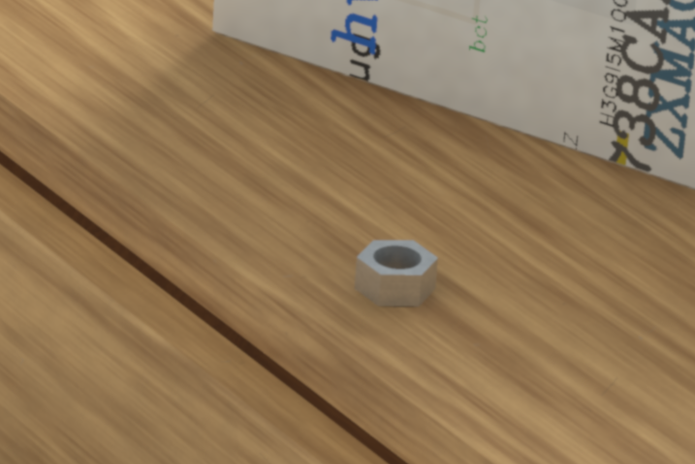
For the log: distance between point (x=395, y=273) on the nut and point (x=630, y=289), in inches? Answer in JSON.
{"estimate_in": 1.8}
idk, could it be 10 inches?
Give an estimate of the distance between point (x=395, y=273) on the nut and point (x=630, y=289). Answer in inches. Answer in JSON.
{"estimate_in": 1.8}
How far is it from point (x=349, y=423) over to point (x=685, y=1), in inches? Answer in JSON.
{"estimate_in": 8.8}
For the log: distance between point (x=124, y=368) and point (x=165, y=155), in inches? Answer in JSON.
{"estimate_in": 1.8}
